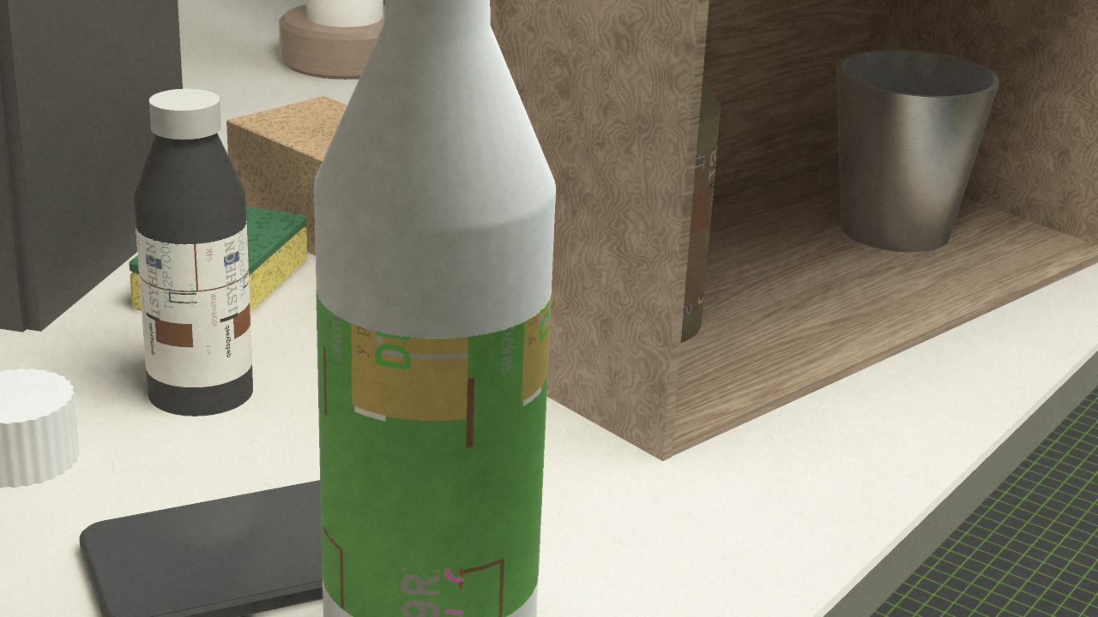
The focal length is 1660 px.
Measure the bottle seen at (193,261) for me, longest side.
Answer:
14.9 centimetres
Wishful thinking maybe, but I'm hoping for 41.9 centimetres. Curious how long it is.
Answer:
14.9 centimetres
